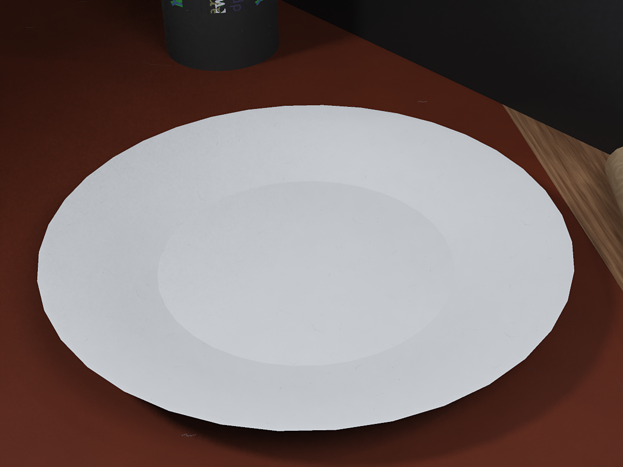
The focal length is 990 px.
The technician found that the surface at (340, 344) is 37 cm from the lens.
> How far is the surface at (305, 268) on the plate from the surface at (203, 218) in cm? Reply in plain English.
I get 5.8 cm.
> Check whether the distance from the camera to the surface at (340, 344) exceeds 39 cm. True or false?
False.
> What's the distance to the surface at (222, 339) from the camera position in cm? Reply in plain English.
Depth: 37.4 cm.
